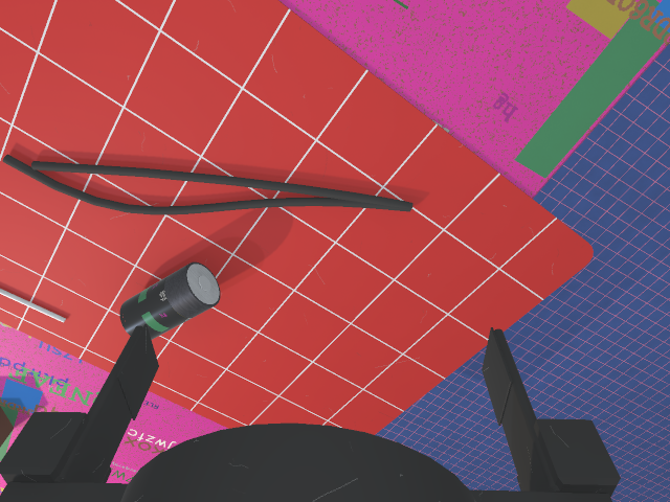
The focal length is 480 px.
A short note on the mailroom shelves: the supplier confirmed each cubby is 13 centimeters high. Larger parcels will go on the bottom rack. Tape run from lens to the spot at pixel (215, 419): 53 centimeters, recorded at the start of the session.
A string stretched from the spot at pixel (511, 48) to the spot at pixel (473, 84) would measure 3.1 centimeters.
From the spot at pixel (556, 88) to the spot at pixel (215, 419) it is 45.7 centimeters.
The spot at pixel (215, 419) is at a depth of 53 centimeters.
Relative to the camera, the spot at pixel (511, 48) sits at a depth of 31.7 centimeters.
